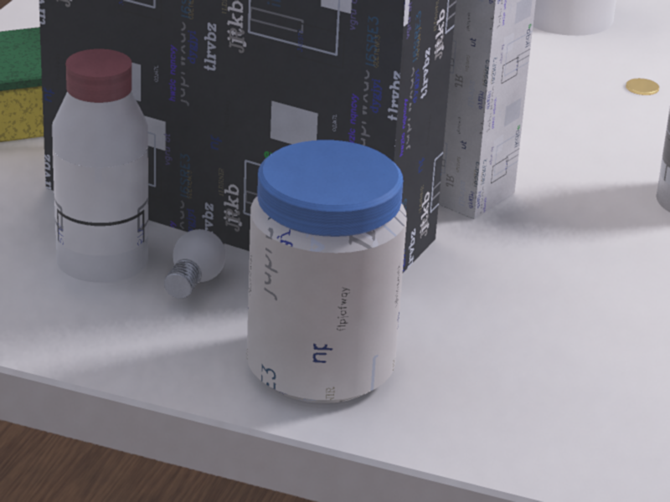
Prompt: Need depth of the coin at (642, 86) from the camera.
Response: 111 cm

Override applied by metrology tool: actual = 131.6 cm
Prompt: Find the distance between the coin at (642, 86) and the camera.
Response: 131.6 cm

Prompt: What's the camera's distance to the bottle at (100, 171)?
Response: 103 cm

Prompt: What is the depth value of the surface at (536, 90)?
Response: 130.8 cm

